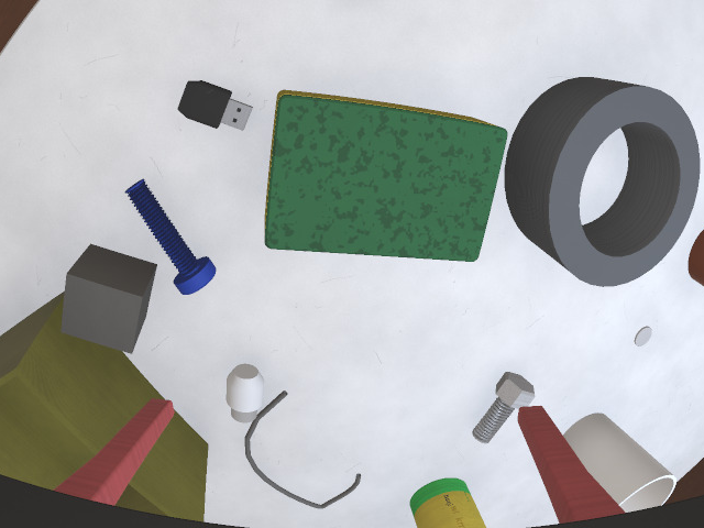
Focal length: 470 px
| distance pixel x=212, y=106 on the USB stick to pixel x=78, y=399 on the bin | 15.6 cm |
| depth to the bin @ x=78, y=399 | 19.6 cm |
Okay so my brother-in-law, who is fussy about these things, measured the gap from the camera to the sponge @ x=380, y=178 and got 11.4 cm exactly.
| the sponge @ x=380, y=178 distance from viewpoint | 11.4 cm |
